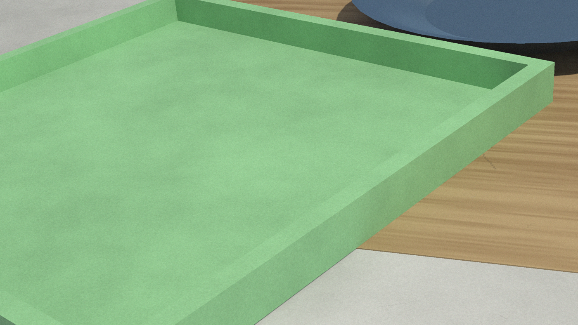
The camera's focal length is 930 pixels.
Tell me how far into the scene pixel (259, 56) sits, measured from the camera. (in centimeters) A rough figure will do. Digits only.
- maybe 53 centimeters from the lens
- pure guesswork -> 46
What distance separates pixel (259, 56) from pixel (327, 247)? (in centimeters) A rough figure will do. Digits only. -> 19
